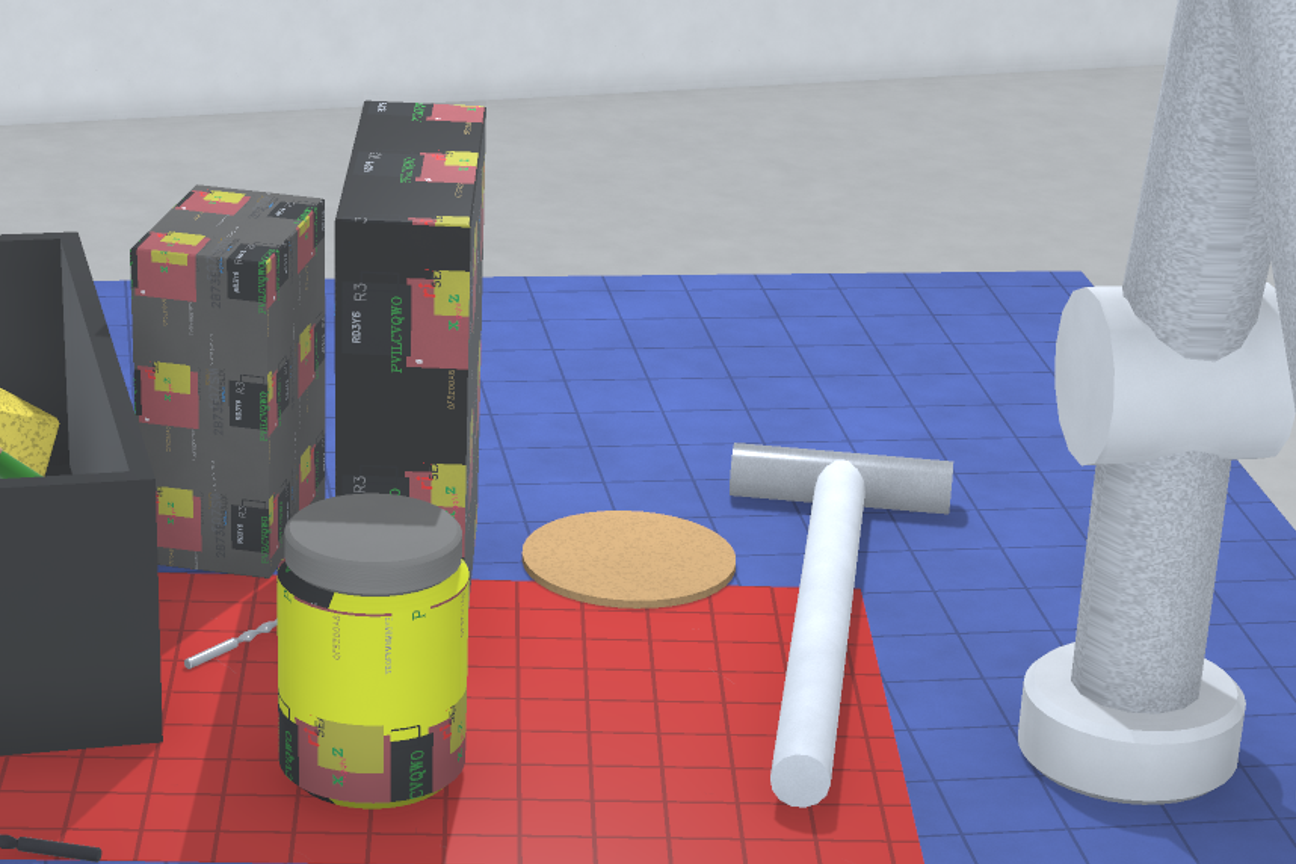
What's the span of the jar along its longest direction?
0.13 m
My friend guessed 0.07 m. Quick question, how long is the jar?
0.13 m
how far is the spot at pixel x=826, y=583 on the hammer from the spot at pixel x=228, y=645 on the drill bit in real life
0.27 m
